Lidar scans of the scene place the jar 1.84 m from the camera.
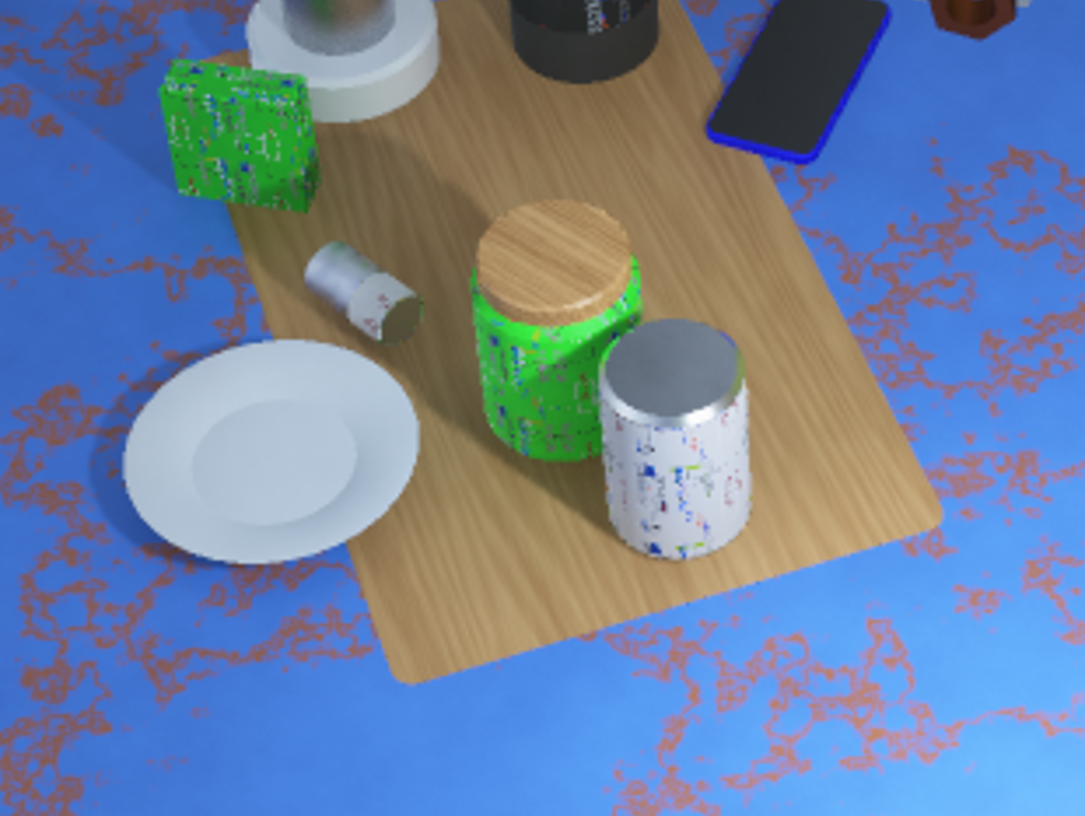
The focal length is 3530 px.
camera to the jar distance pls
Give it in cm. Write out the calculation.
Distance from the camera ≈ 184.0 cm (from the question)
So the depth is 184.0 cm.
